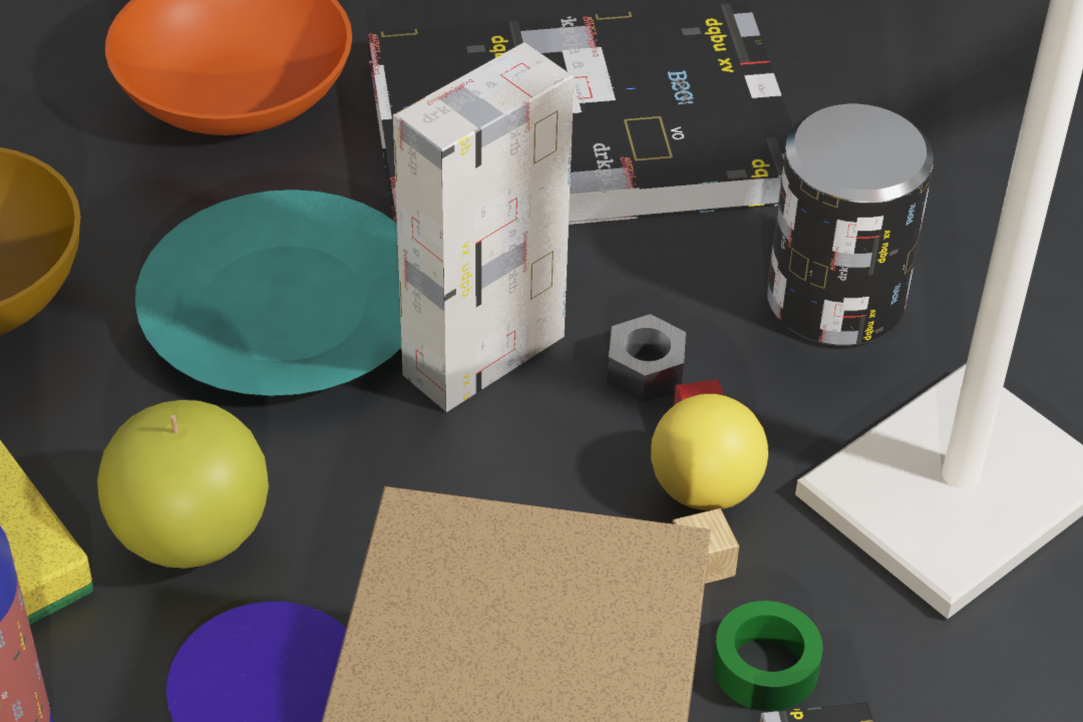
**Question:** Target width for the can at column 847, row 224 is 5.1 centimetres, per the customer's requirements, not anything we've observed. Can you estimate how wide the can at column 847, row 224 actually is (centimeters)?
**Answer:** 7.2 cm

